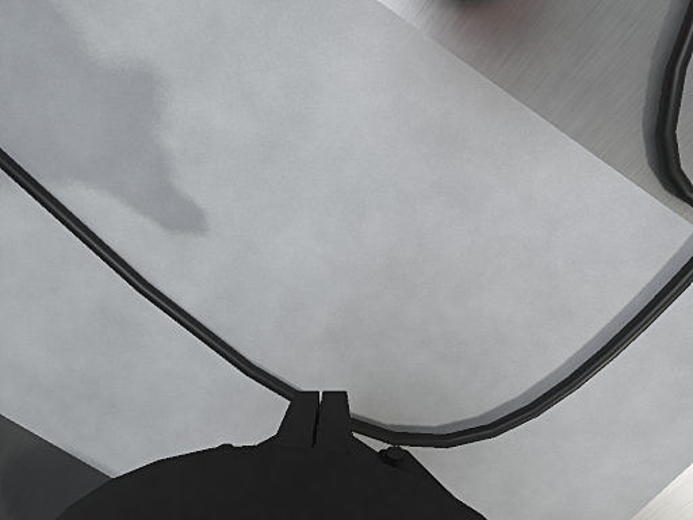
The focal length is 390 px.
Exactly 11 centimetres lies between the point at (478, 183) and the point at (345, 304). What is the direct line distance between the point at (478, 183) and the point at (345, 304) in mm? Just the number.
110
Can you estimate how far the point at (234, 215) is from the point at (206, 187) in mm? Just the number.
24
